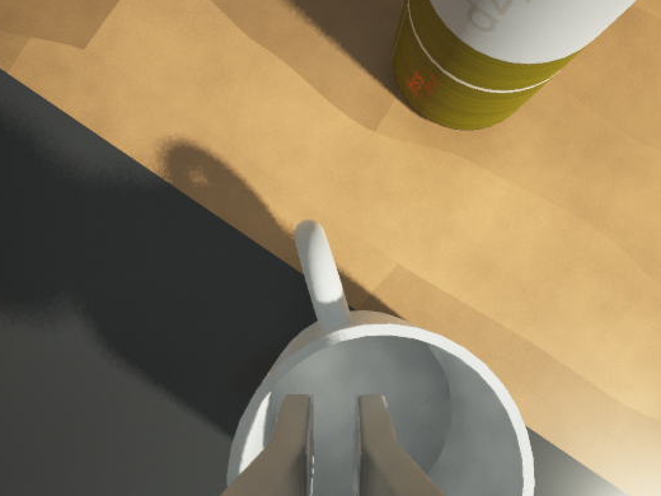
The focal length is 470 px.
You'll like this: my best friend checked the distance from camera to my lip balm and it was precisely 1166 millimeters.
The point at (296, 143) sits 213 millimeters from the camera.
